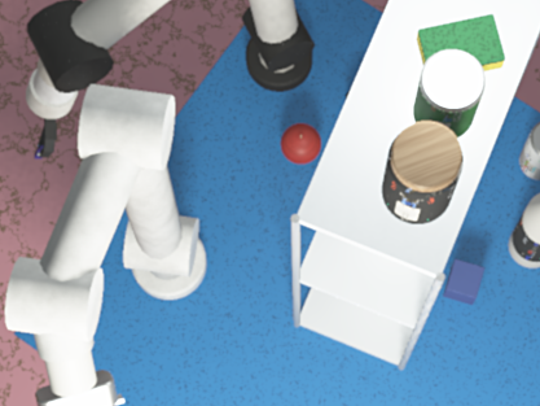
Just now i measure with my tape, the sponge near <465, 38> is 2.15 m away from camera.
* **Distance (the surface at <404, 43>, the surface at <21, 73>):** 1.98 m
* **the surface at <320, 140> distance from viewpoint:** 2.98 m
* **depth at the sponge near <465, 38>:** 2.15 m
